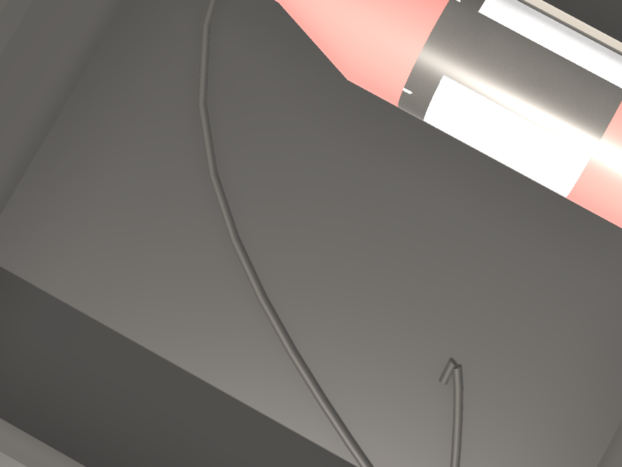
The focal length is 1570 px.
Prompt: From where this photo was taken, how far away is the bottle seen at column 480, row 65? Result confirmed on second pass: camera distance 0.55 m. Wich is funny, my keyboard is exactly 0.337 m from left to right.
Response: 0.55 m

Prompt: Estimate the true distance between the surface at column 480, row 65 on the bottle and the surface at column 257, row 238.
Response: 0.144 m

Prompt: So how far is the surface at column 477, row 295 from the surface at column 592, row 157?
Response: 0.116 m

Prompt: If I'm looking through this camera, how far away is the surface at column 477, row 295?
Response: 0.647 m

